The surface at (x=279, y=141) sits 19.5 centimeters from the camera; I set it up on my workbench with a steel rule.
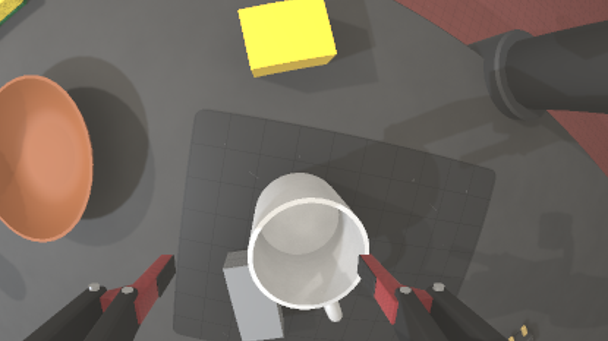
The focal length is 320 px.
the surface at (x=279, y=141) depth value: 19.5 centimeters.
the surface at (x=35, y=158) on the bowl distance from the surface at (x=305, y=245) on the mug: 20.7 centimeters.
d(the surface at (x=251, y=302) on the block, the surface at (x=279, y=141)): 10.1 centimeters.
